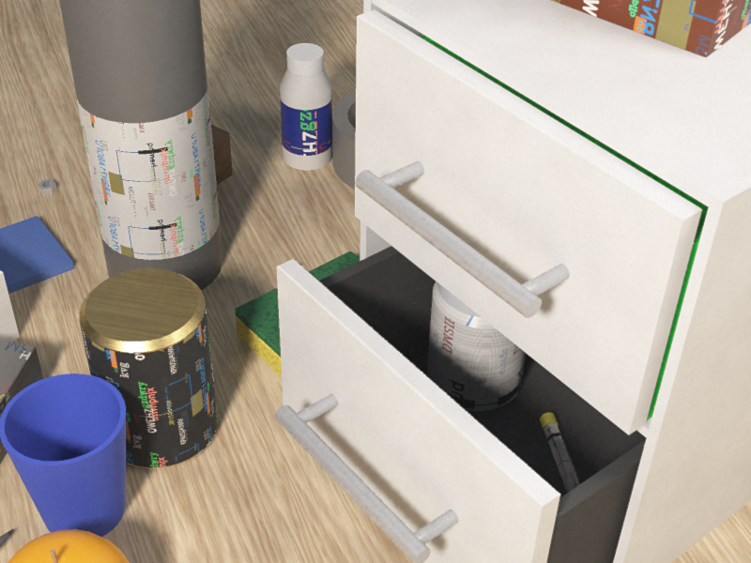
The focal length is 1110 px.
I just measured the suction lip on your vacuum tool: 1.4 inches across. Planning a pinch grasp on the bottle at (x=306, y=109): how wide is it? 1.7 inches
